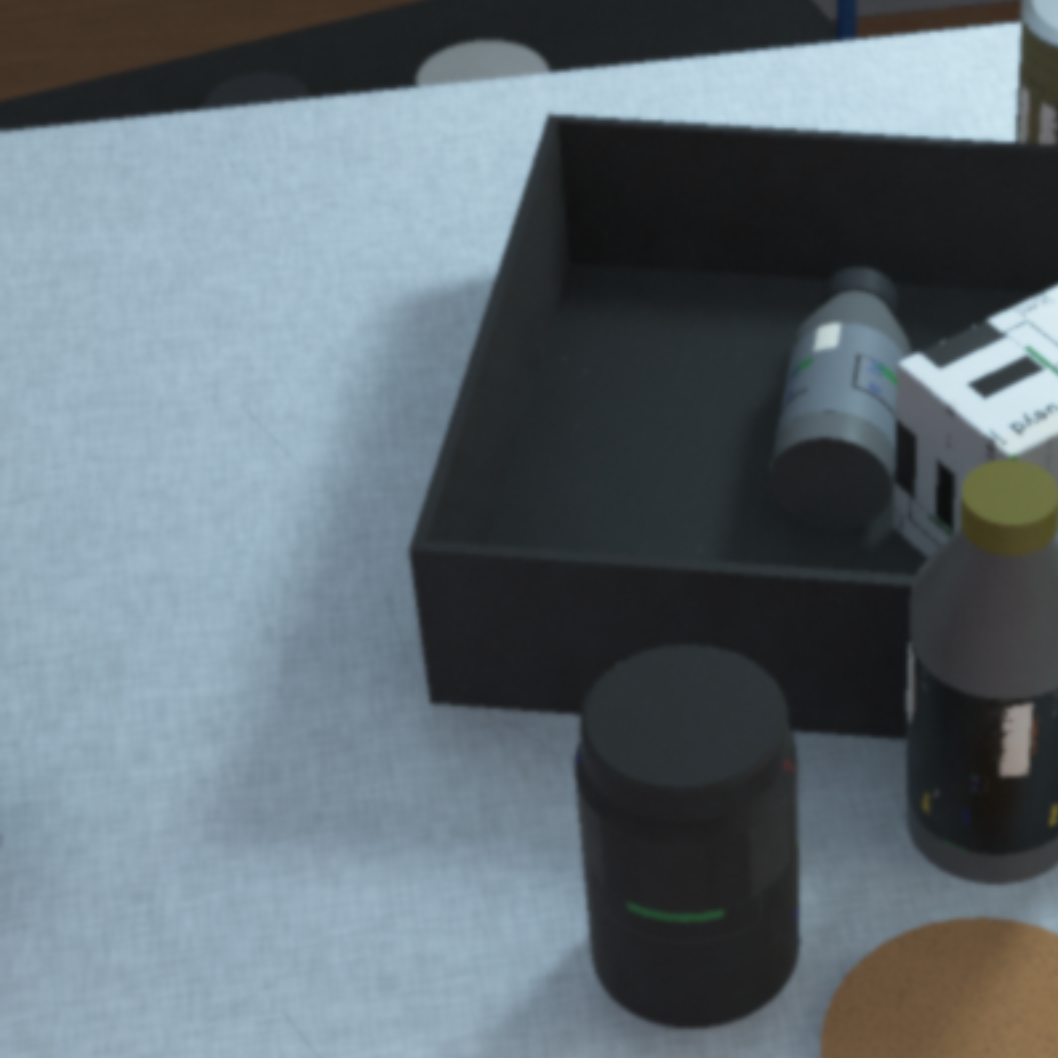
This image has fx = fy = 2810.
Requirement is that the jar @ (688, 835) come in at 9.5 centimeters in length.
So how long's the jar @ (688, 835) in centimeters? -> About 12.3 cm
